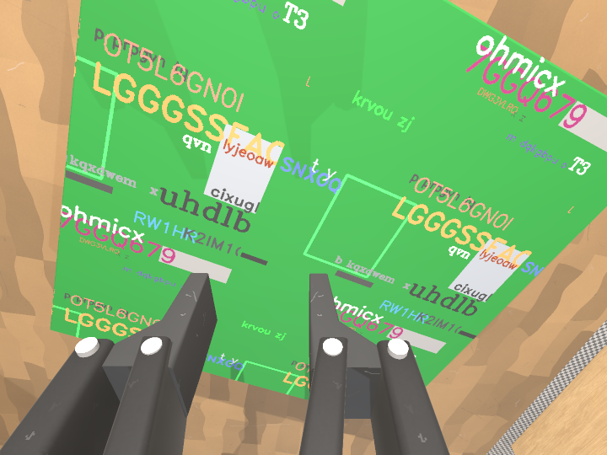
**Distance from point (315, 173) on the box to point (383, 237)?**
approx 0.041m

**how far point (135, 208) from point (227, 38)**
Straight line: 0.076m.

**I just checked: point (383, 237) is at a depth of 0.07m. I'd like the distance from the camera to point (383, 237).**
From what you told me, 0.07m.

